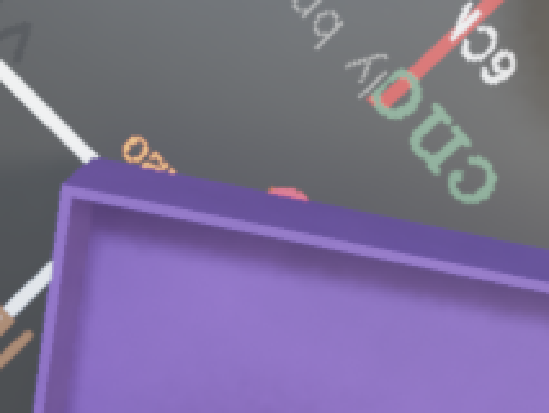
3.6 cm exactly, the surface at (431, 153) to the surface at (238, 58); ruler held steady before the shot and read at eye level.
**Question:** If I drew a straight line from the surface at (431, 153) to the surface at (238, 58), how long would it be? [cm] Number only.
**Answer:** 3.6

